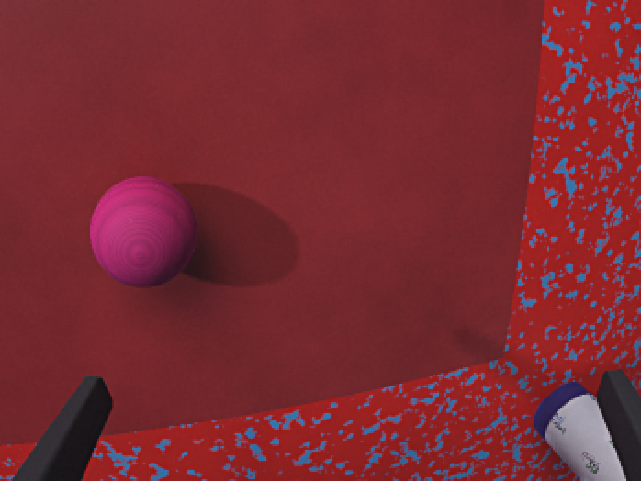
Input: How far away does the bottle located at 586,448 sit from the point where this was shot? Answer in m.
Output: 0.266 metres
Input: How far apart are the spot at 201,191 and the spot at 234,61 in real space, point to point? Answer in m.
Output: 0.052 metres
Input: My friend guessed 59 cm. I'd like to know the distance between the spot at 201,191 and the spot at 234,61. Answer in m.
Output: 0.052 metres
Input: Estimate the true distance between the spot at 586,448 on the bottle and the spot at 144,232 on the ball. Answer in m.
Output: 0.271 metres
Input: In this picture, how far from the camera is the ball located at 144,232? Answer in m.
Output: 0.163 metres
